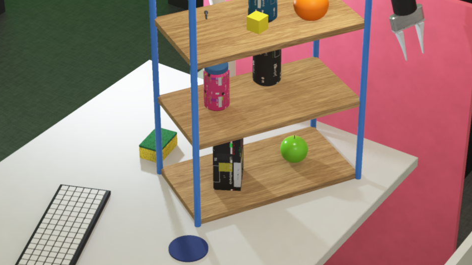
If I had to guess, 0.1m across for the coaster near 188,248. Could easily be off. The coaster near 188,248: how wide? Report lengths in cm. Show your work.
Depth ≈ 277.8 cm
Edges: (168, 248), (208, 248)
Size in the image = 208 - 168 = 40 px
Focal length ≈ 1210 px
Real size = depth × size in the image / focal length = 277.8 × 40 / 1210 = 9.2 cm
